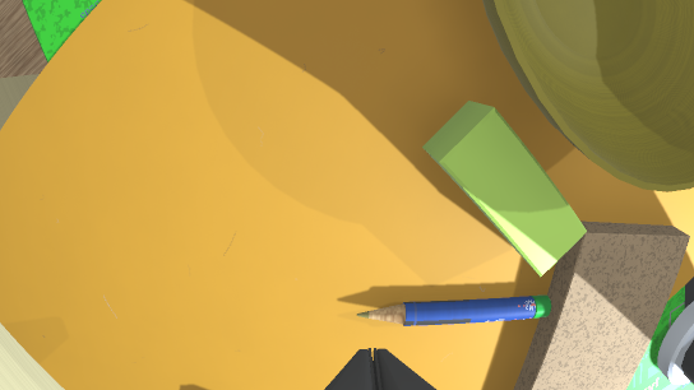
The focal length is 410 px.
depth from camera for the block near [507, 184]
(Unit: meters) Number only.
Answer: 0.179
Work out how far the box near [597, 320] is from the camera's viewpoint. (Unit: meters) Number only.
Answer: 0.227
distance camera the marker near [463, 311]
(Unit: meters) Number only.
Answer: 0.228
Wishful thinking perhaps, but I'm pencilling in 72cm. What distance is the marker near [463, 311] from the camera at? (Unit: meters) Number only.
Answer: 0.228
